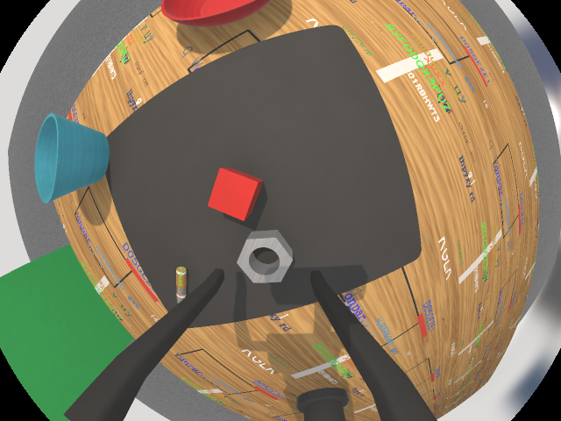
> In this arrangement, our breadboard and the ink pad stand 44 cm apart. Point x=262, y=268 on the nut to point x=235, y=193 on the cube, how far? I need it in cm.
6.9 cm.
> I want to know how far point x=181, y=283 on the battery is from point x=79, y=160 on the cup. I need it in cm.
16.2 cm.
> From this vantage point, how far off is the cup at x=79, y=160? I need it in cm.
10.8 cm.
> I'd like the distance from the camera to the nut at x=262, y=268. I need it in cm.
15.8 cm.
